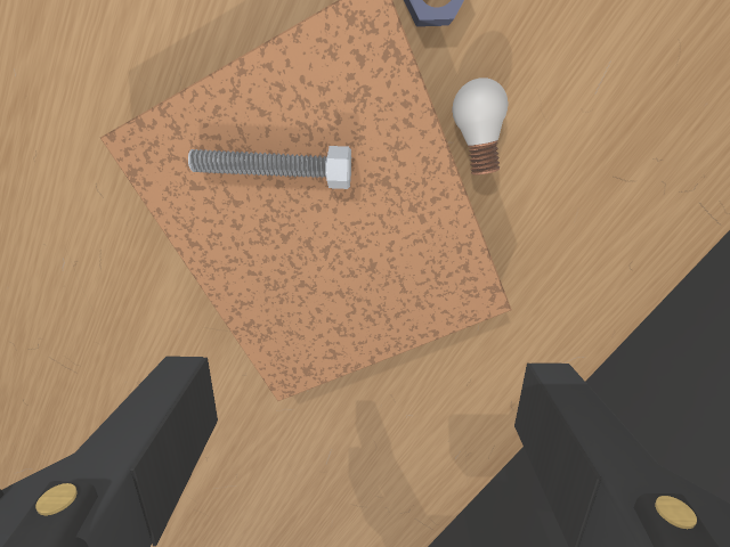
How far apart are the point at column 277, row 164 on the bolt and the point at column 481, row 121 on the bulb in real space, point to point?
9.1 cm
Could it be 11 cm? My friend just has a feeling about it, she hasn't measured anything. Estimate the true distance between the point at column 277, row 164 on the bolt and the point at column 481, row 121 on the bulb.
9.1 cm
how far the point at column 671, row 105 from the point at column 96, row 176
29.3 cm
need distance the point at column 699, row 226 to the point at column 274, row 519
33.9 cm
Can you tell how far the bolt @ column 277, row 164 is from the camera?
17 cm
